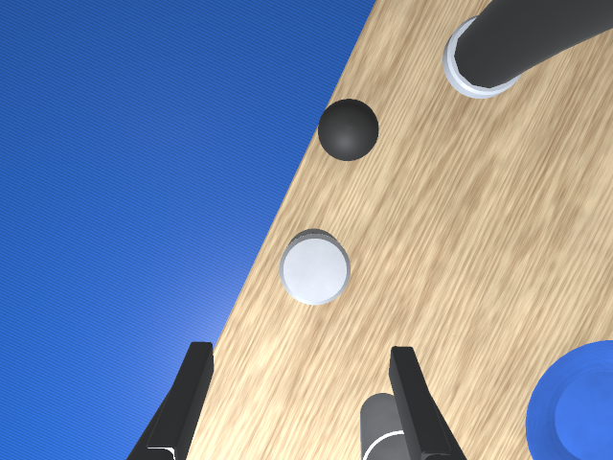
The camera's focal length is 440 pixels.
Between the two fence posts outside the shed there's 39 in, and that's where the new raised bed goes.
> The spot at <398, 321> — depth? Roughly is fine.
21 in
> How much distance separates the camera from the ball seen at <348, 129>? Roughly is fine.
18 in
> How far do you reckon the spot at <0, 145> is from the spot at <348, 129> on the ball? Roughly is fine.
45 in
